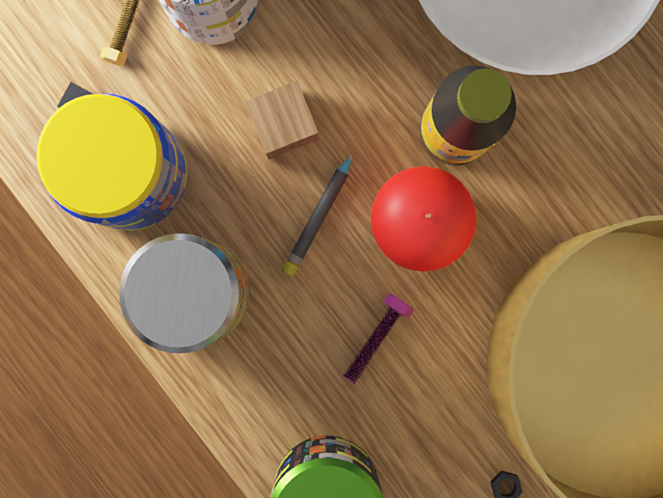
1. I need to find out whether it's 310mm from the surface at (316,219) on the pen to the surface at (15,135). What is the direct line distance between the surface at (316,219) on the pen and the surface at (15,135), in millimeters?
224
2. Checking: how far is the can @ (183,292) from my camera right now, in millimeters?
690
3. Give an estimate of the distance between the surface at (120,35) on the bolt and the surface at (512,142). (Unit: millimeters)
289
